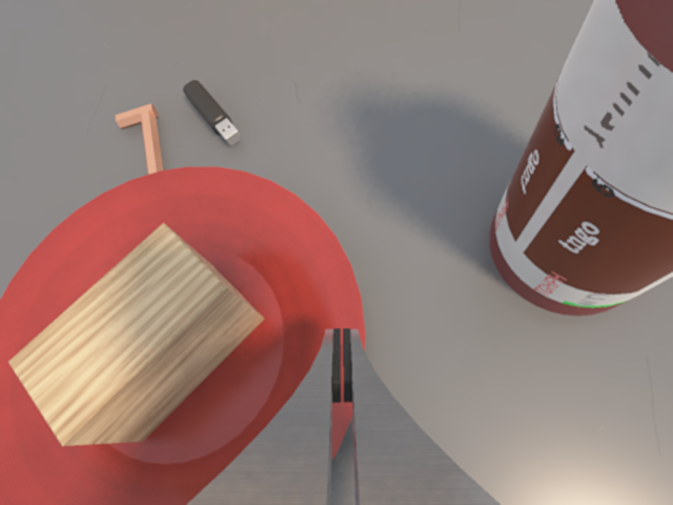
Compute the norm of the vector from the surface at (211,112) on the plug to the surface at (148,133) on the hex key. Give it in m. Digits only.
0.04
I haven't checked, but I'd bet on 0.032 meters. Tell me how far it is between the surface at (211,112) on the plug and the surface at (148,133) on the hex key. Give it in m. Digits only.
0.04
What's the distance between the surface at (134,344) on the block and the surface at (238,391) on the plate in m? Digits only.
0.056
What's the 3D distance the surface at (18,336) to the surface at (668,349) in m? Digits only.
0.286
